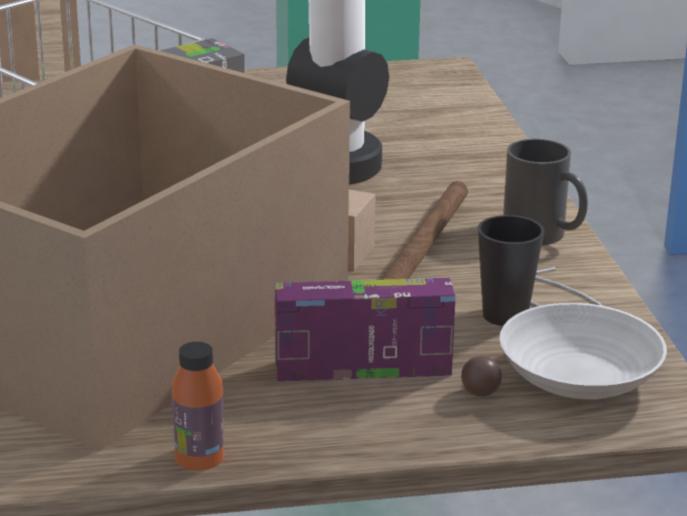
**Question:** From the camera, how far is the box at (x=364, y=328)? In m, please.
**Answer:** 1.57 metres or so.

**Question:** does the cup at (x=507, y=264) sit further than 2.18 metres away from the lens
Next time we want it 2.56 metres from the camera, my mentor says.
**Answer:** no

